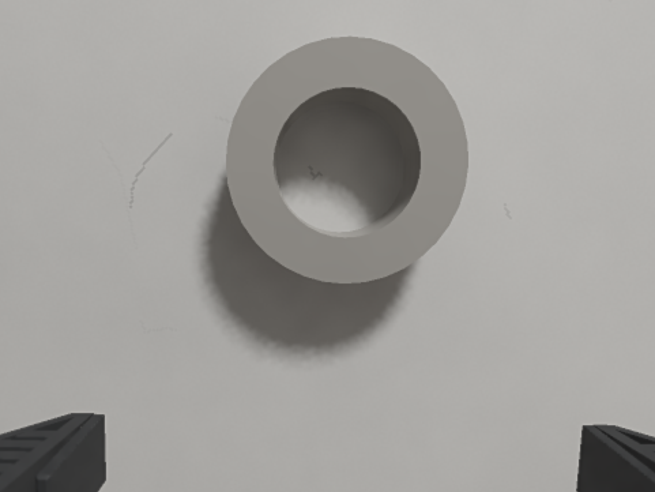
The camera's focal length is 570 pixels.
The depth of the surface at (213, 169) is 0.142 metres.
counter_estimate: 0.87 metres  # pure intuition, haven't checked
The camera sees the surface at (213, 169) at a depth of 0.142 metres.
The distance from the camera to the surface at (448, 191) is 0.127 metres.
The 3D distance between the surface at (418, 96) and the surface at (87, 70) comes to 0.08 metres.
